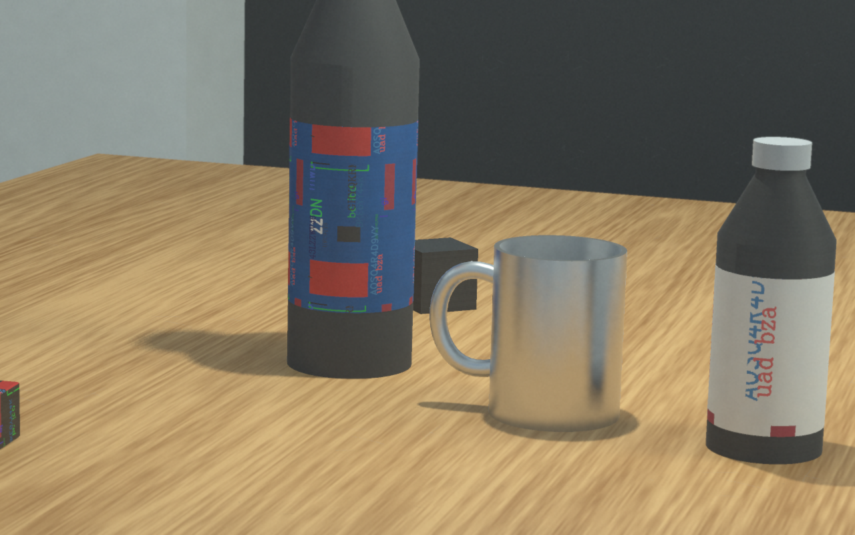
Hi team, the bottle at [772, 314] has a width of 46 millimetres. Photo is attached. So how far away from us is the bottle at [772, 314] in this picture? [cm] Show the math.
Real span = 4.6 cm (from the question)
Edges: (713, 296), (832, 304)
Apparent span = sqrt((832 - 713)^2 + (304 - 296)^2) = 119 px
Focal length: about 2090 px
Depth = focal length * real span / apparent span = 2090 * 4.6 / 119 = 80.8 cm
